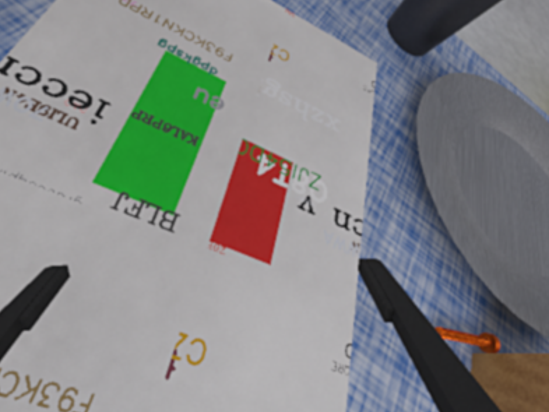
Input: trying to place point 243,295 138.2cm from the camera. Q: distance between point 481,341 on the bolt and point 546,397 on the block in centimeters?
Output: The distance is about 4.1cm.
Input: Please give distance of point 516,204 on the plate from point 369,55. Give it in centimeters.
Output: Around 16.7cm, point to point.
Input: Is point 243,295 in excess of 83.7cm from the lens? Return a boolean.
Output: False
